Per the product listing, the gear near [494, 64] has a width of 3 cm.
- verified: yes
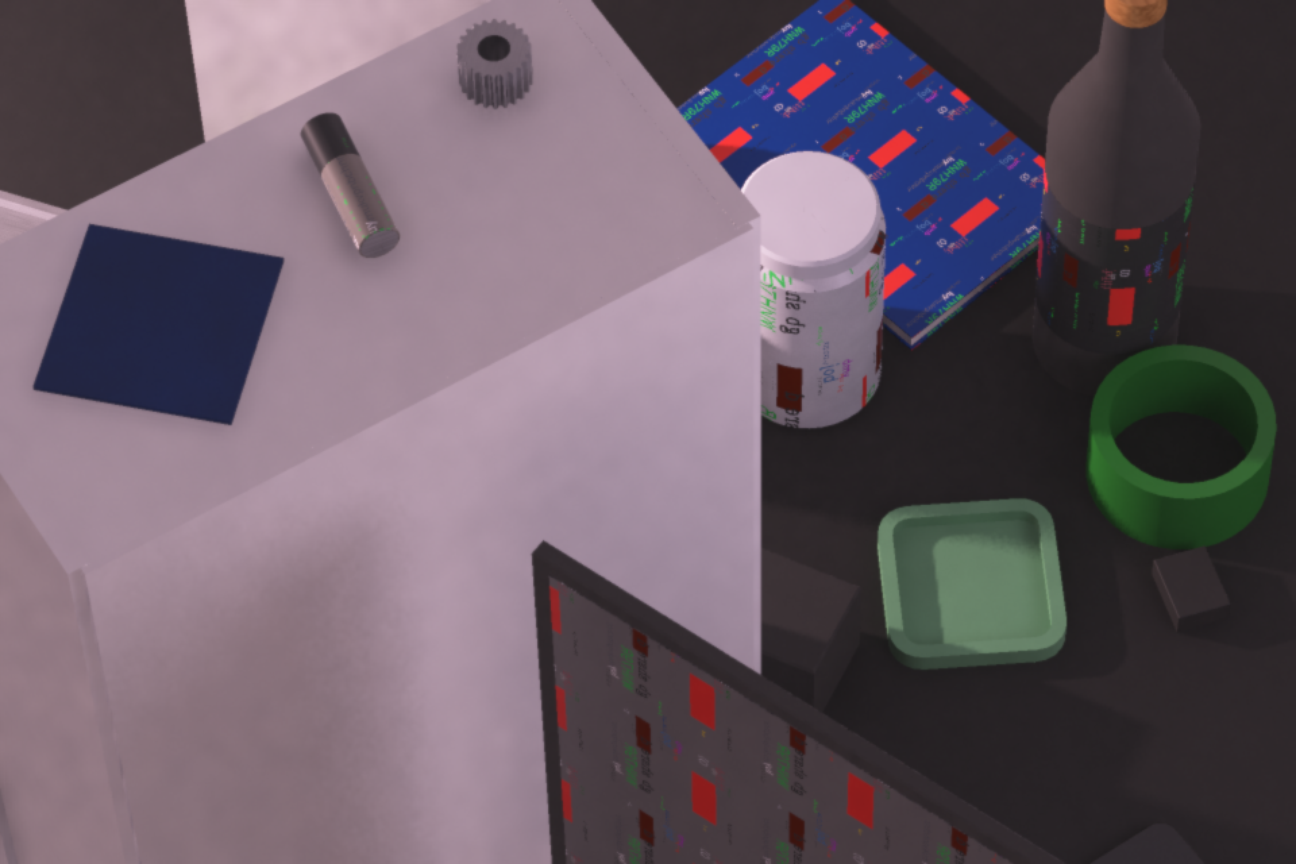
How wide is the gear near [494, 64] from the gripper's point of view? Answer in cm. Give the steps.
Real size = 3.0 cm (as stated)
So the width is 3.0 cm.
